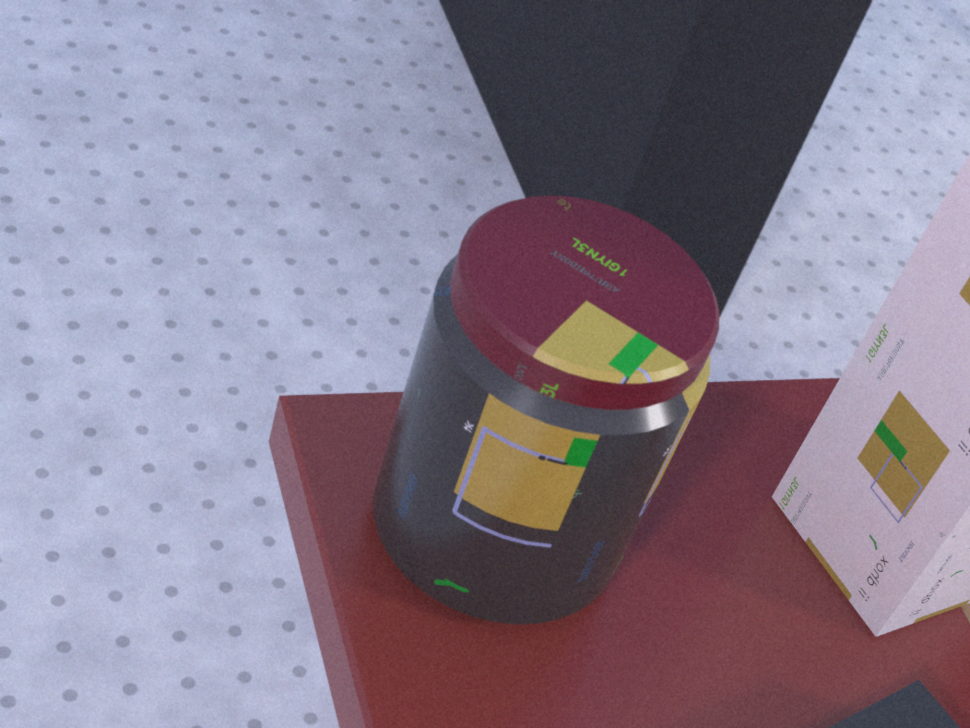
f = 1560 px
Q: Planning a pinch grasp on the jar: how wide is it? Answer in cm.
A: 8.6cm.
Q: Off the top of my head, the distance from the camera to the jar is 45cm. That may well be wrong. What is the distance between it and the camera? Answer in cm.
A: 44.9cm.
